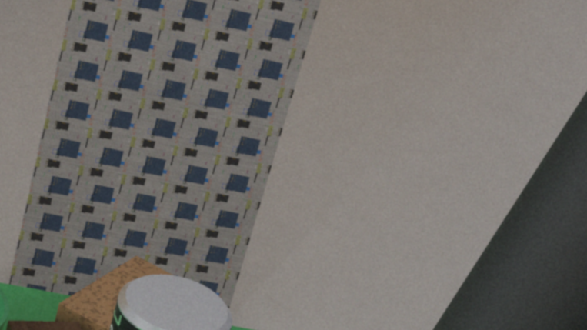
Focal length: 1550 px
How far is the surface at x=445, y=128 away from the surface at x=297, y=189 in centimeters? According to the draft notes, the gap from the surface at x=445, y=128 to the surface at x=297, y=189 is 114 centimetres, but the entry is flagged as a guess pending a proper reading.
Roughly 62.1 cm.
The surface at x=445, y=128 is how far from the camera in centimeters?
Roughly 371.1 cm.
